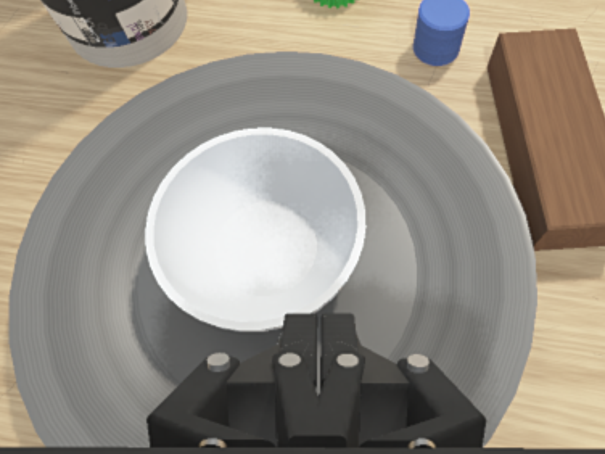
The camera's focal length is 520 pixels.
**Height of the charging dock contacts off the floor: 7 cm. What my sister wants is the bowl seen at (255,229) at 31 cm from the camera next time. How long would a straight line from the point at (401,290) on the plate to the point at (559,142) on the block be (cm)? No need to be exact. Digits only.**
9

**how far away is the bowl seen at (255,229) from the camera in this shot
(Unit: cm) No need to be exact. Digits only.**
23

